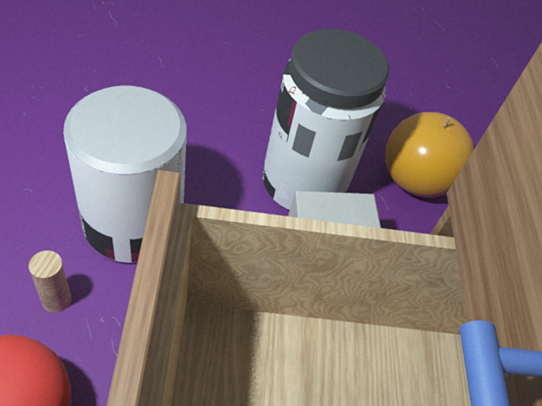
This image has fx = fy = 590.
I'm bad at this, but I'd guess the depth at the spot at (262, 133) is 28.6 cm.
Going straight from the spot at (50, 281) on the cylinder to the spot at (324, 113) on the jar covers 20.3 cm.
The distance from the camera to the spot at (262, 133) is 52.4 cm.
